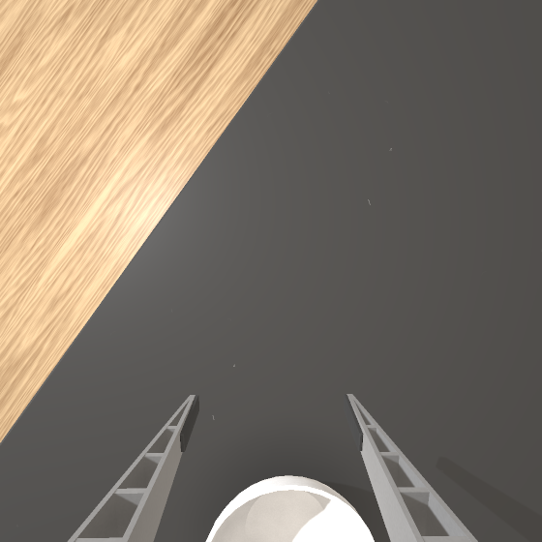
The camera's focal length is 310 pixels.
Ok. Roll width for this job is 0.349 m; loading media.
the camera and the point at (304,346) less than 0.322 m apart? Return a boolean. true
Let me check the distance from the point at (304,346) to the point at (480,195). 0.175 m
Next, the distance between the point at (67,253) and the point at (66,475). 0.941 m
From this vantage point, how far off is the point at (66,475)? 0.238 m
